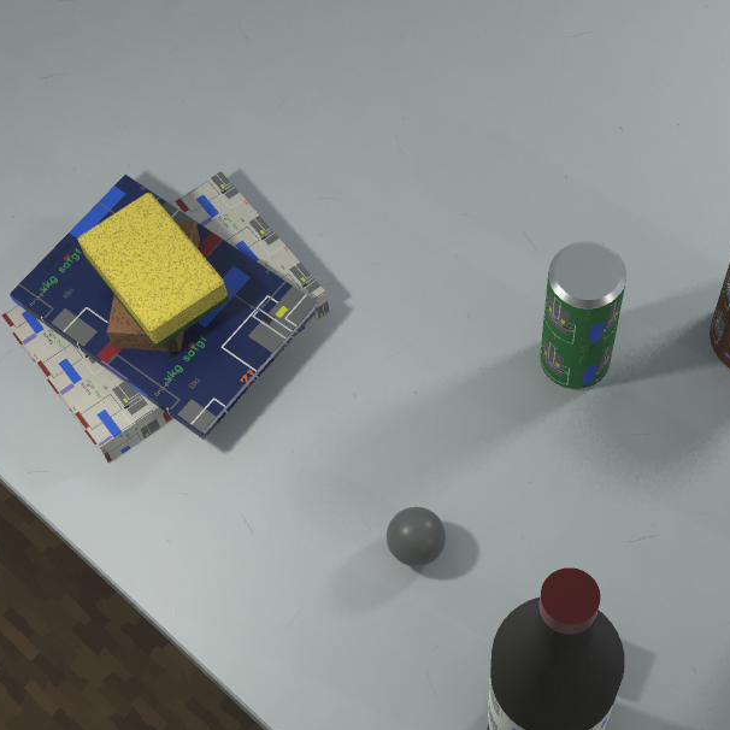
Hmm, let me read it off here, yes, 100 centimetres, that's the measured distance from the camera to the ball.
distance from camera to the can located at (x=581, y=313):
97.3 centimetres
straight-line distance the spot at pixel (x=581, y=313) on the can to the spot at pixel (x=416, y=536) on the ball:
18.4 centimetres
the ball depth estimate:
100 centimetres
